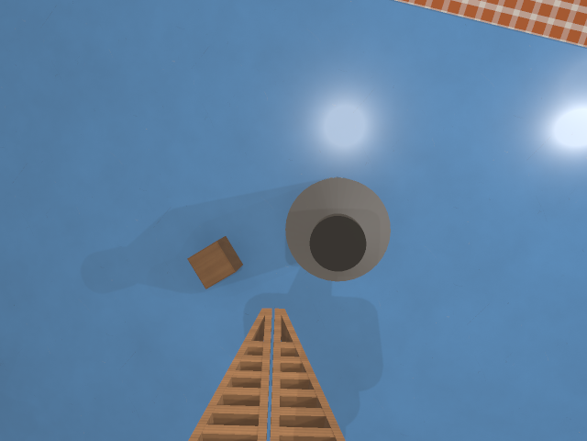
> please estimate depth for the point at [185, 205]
40.2 cm
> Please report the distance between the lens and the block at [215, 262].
37 cm
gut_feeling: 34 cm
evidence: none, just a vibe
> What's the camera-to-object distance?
37 cm
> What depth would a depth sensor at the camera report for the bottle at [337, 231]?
21.5 cm
